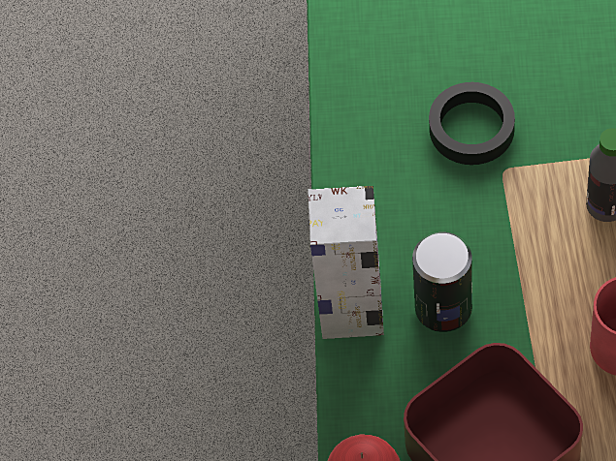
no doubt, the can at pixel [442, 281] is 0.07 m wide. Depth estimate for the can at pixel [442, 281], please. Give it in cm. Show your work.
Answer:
Physical span = 7.0 cm (given)
Edges: (413, 282), (471, 282)
Apparent span = 471 - 413 = 58 px
Focal length: about 2290 px
Depth = focal length * physical span / apparent span = 2290 * 7.0 / 58 = 276.4 cm
